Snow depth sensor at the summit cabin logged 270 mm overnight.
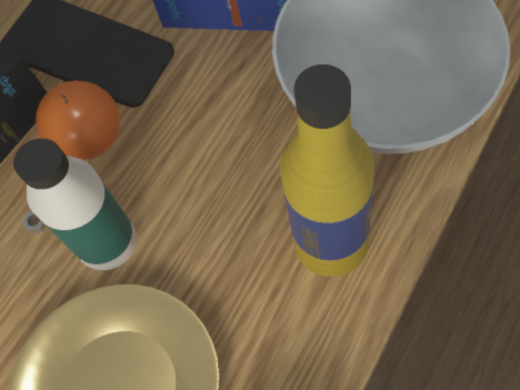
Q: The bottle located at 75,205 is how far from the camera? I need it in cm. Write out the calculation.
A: True size ≈ 4.6 cm
Edge pixels: (49, 228), (98, 178)
Size in the image = sqrt((98 - 49)^2 + (228 - 178)^2) = 70 px
Focal length ≈ 760 px
Distance = focal length * true size / size in the image = 760 * 4.6 / 70 = 49.9 cm
